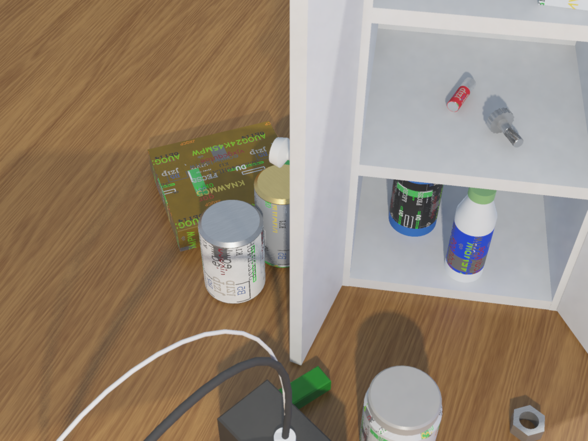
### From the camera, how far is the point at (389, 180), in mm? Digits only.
1104

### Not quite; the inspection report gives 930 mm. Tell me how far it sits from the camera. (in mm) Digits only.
930

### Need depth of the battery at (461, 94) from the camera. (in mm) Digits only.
765

